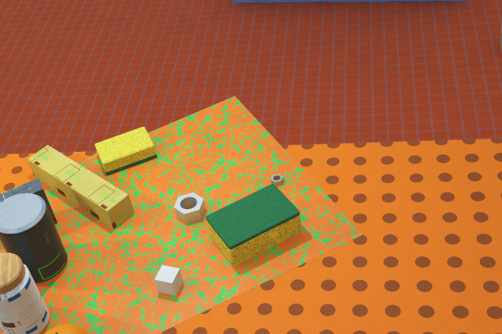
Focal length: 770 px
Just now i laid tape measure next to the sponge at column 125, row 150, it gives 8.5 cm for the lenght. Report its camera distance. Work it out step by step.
Real span ≈ 8.5 cm, as given
Opposite edges: (100, 160), (152, 141)
Span in pixels = √((152 - 100)² + (160 - 141)²) = 55 px
Distance from the camera = focal length · real span / span in pixels = 770 · 8.5 / 55 = 119.0 cm
